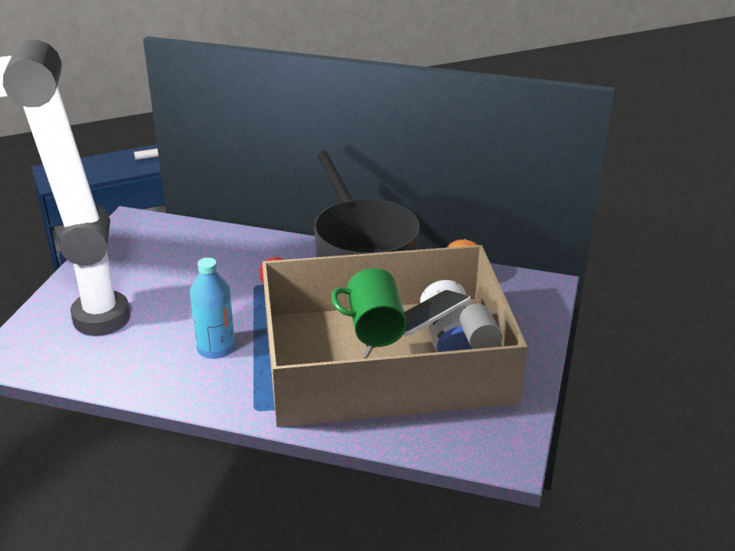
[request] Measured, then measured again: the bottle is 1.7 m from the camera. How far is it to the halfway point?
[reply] 0.85 m
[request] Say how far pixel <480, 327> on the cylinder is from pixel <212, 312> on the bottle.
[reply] 0.47 m
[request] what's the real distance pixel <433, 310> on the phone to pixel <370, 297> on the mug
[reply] 0.14 m
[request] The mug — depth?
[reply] 1.62 m
